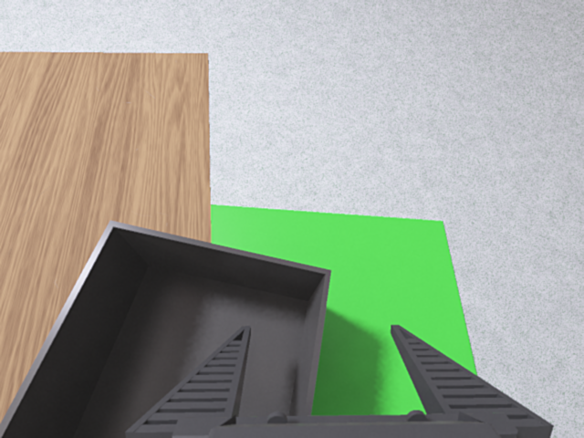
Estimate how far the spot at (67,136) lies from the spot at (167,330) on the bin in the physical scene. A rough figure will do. 15 cm
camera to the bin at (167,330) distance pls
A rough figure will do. 16 cm
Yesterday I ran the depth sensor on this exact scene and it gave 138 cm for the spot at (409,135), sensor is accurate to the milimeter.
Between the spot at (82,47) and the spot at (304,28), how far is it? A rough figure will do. 107 cm
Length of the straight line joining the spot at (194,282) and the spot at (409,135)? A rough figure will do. 140 cm
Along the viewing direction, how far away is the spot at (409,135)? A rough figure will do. 138 cm
